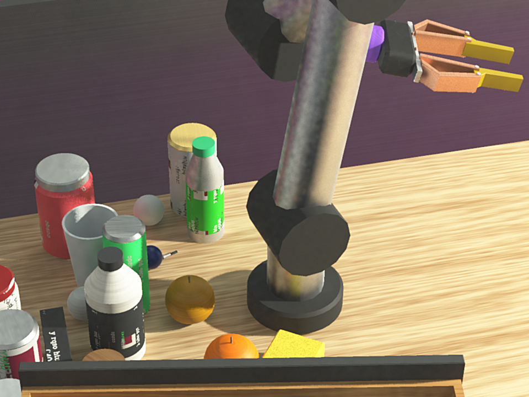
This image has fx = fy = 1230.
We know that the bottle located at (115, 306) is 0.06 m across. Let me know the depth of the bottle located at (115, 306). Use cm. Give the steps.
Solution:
True size ≈ 6.0 cm, as given
Edge pixels: (86, 306), (142, 301)
Size in the image = √((142 - 86)² + (306 - 301)²) = 56 px
Depth = focal length × true size / size in the image = 1230 × 6.0 / 56 = 131.8 cm
